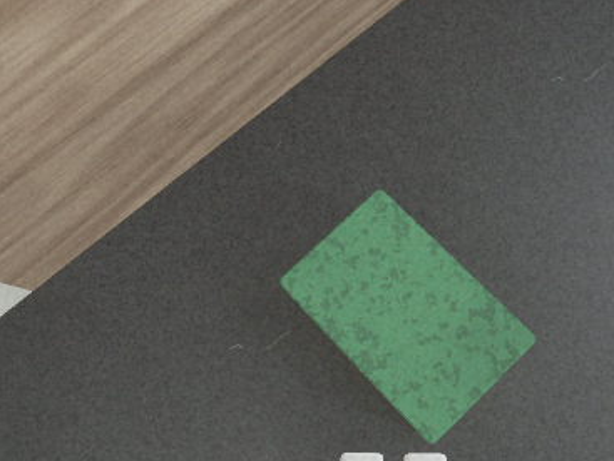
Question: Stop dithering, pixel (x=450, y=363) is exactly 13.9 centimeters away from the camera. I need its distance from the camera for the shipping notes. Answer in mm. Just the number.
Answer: 139

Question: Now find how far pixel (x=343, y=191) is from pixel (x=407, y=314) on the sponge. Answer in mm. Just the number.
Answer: 64

